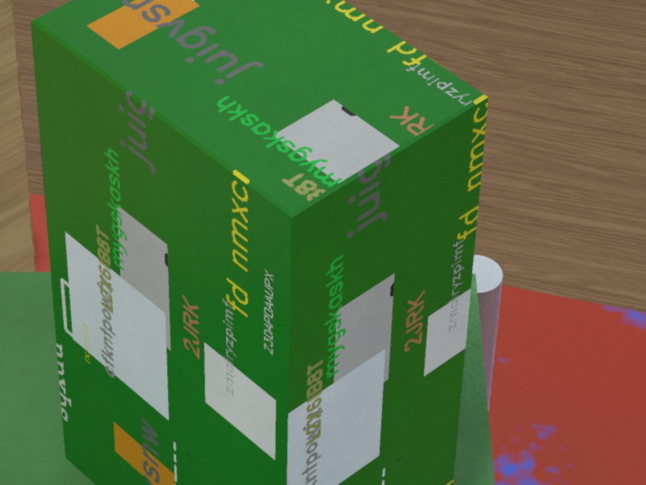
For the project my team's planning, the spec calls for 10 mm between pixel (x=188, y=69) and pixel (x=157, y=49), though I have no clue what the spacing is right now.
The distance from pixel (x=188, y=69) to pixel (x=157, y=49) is 11 mm.
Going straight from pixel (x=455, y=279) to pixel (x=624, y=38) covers 1815 mm.
